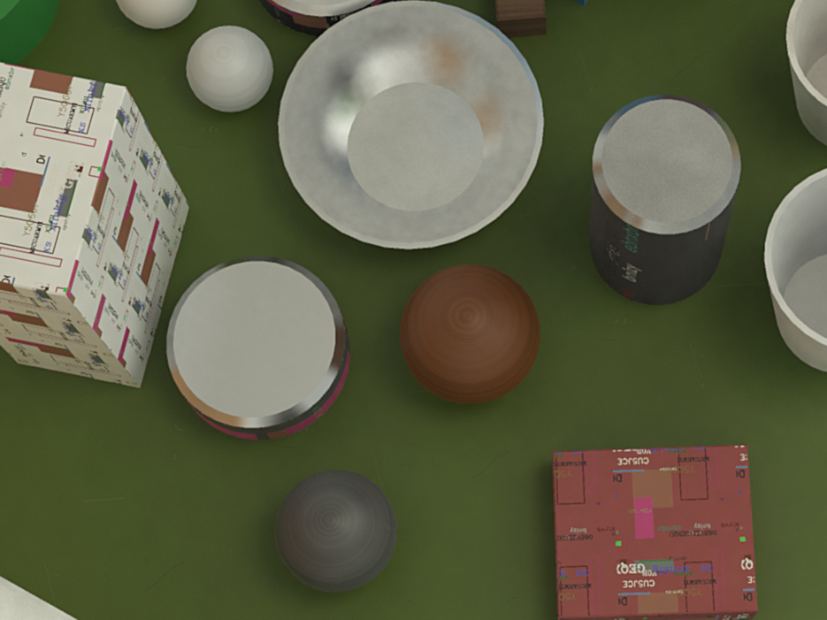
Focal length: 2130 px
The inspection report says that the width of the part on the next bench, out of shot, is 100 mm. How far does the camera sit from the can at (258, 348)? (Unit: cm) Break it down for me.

True size ≈ 8.3 cm
Endpoints: (175, 381), (340, 315)
Apparent size = √((340 − 175)² + (381 − 315)²) = 178 px
Distance from the camera = focal length × true size ÷ apparent size = 2130 × 8.3 ÷ 178 = 99.3 cm
